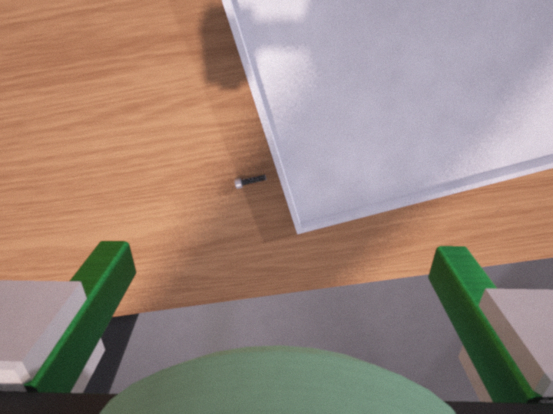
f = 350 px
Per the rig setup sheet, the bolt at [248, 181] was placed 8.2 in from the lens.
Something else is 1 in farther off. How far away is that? 9.2 in
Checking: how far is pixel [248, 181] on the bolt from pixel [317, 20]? 3.6 in
